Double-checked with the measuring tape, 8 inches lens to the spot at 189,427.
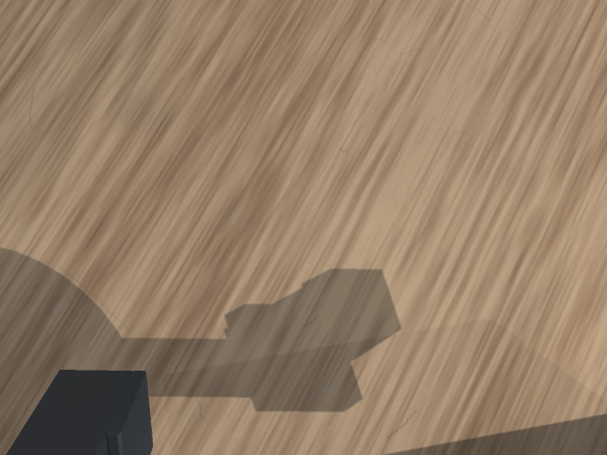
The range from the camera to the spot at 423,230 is 8.6 inches.
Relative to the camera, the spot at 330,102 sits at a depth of 9 inches.
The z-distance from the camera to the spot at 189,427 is 8 inches.
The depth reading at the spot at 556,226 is 8.7 inches.
